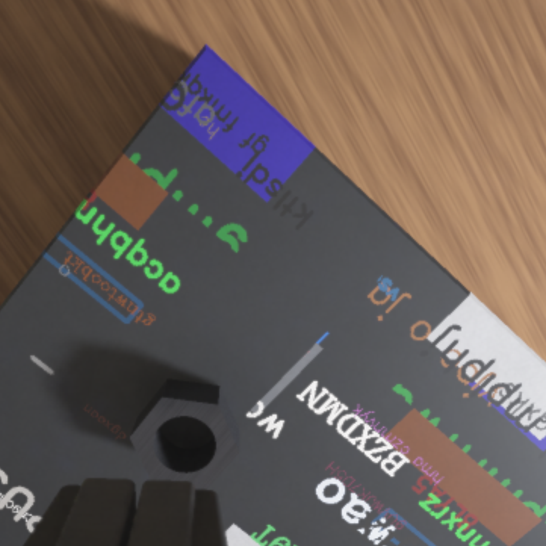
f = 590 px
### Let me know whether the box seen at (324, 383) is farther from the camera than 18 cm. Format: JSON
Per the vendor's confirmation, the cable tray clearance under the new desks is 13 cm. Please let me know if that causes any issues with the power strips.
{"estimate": false}

